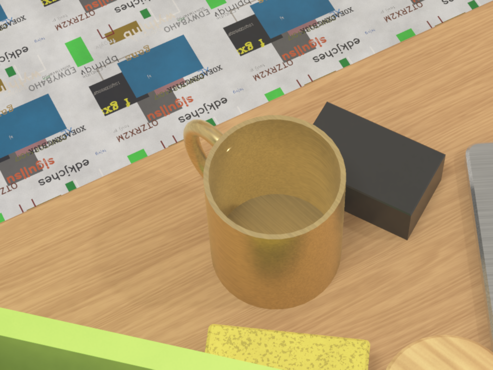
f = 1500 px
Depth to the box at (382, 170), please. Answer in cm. 92 cm.
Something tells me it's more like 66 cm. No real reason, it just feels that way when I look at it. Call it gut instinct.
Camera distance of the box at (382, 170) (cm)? 92 cm.
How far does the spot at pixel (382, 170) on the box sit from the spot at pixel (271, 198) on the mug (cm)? 7 cm.
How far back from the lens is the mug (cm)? 95 cm.
